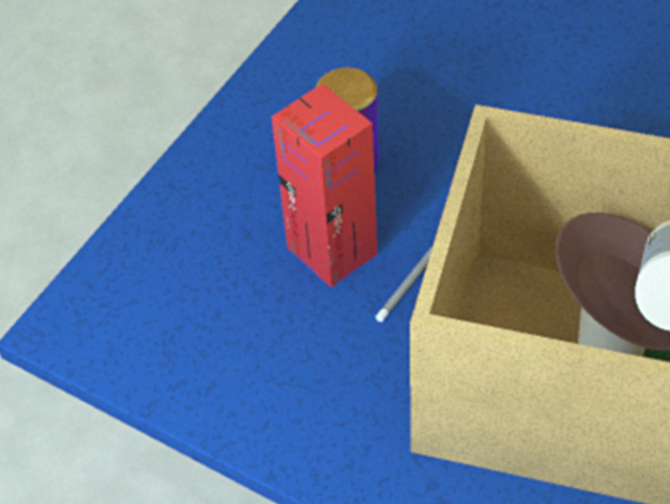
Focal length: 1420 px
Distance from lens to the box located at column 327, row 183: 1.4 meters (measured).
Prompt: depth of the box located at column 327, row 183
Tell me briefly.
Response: The depth is 1.4 meters.

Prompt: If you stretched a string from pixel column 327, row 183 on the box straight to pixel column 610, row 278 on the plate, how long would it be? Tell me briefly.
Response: Straight line: 0.3 meters.

